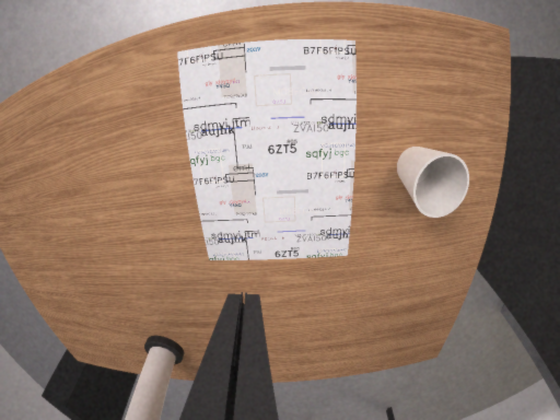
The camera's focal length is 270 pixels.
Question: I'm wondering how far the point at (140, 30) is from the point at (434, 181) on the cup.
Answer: 1076 millimeters

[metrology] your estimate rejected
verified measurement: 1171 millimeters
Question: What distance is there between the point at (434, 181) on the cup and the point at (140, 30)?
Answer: 1171 millimeters

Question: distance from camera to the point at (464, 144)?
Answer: 347 millimeters

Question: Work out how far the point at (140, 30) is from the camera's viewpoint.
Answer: 848 millimeters

